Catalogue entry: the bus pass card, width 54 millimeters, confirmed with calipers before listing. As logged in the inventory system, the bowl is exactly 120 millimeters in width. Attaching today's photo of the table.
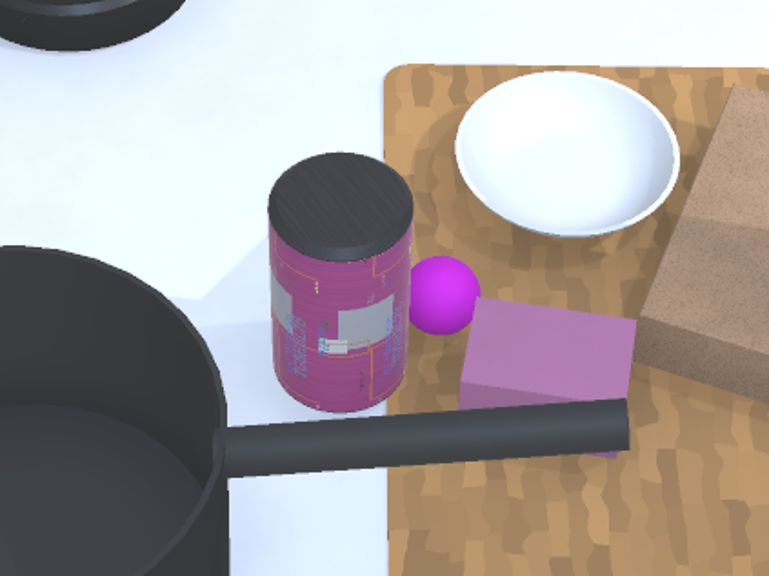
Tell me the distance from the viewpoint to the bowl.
It's 1189 millimeters away.

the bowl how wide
It's 120 millimeters, as stated.

